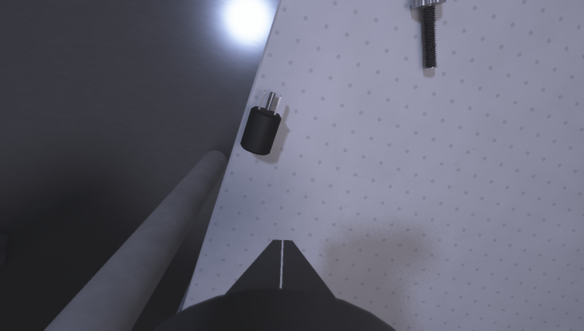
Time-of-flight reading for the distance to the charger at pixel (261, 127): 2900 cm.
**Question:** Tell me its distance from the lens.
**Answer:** That 2900 cm doesn't fit this picture. I'd estimate 23.2 cm.

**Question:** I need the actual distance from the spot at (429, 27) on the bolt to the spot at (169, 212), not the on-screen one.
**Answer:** about 59.4 cm

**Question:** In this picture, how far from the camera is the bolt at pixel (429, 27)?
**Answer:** about 23.4 cm

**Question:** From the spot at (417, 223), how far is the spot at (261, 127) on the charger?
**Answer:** about 18 cm

